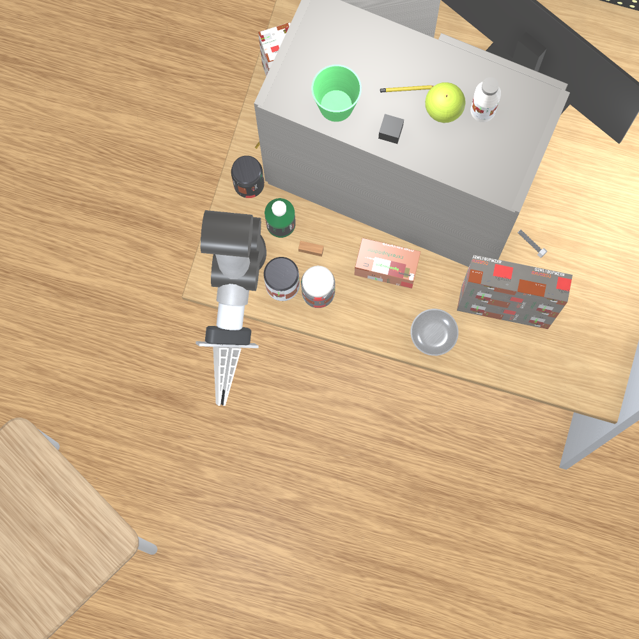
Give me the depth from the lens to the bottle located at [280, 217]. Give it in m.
3.33 m

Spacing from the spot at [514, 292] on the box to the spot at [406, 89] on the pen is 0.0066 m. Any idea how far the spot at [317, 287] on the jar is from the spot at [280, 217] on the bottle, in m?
0.17 m

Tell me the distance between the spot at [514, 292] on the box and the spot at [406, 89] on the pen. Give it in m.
About 0.47 m, going by the photo. Is 0.0066 m a typo?

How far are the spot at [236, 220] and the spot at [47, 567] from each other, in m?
1.13 m

